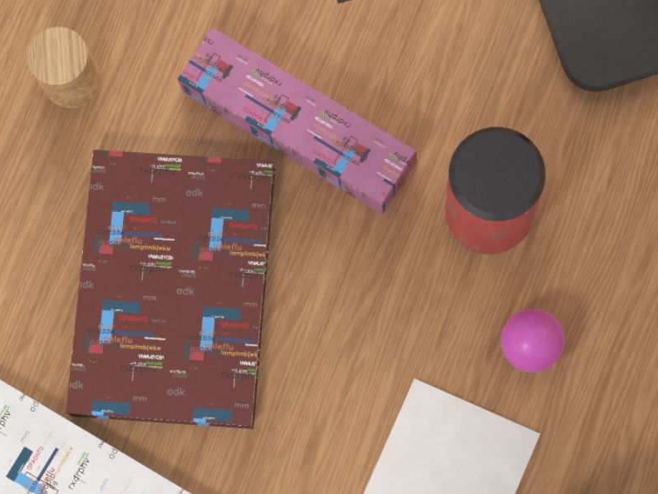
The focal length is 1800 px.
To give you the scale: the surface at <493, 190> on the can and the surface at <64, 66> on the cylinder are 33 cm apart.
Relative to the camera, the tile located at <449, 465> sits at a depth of 129 cm.
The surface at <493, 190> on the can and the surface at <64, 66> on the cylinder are 33 cm apart.
